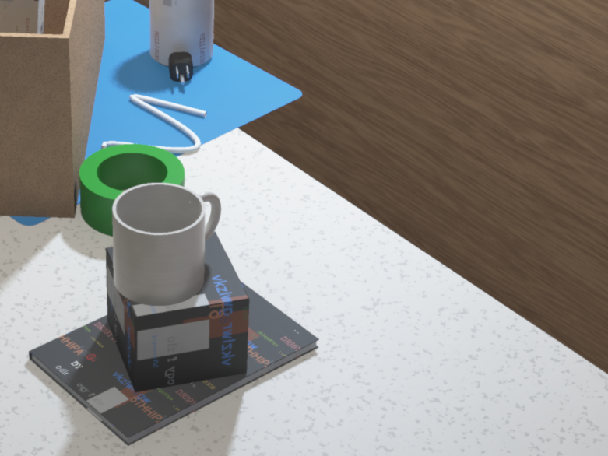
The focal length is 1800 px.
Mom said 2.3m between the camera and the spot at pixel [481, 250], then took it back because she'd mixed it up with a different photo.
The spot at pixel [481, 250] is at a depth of 2.4m.
